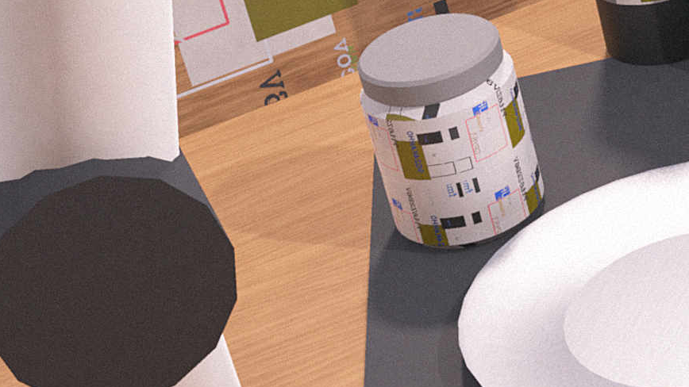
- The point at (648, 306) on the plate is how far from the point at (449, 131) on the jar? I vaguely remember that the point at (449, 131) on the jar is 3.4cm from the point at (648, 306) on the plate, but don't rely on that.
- 13.9cm
